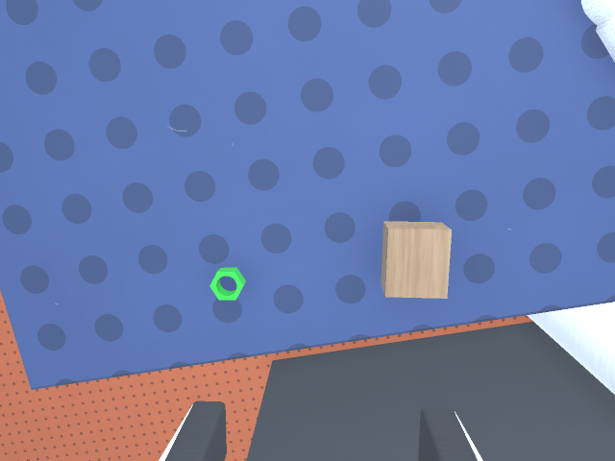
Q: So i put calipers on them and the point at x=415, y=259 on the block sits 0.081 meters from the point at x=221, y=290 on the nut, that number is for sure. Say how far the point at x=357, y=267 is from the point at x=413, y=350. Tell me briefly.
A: 0.623 meters
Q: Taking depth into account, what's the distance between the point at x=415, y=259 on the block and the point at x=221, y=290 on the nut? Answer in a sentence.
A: It comes to 0.081 meters.
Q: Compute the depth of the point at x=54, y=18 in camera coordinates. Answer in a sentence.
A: It's 0.188 meters away.
